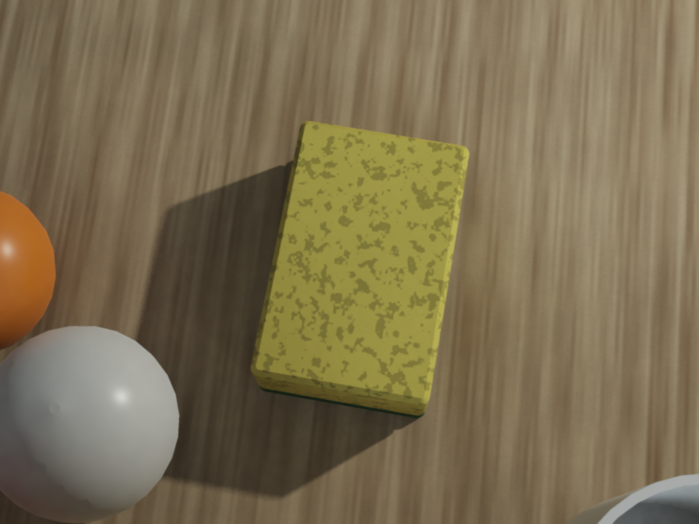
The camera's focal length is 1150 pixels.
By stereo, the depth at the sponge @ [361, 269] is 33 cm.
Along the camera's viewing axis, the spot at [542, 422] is 35 cm out.
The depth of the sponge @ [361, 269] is 33 cm.
